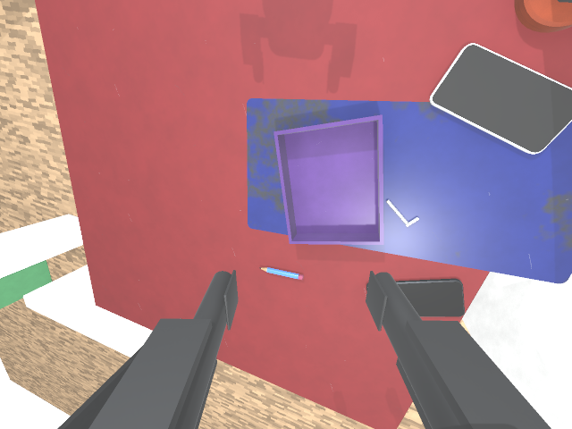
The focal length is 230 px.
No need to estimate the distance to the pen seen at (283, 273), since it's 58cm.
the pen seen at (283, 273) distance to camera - 58cm.
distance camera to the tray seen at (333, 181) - 48cm.
